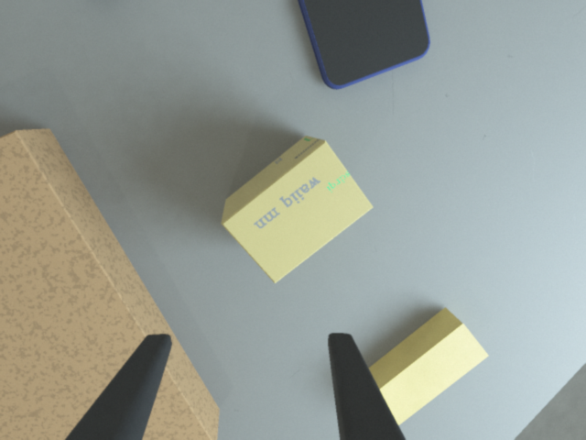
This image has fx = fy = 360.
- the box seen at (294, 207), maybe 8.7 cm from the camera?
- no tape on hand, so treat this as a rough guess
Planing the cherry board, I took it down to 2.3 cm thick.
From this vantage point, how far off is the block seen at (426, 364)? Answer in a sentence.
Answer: The block seen at (426, 364) has a depth from the camera of 28 cm.
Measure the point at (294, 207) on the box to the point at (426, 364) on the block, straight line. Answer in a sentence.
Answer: The segment joining the point at (294, 207) on the box and the point at (426, 364) on the block has a length of 17.7 cm.
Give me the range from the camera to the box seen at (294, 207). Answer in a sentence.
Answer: In camera coordinates, the box seen at (294, 207) has a depth of 19.5 cm.
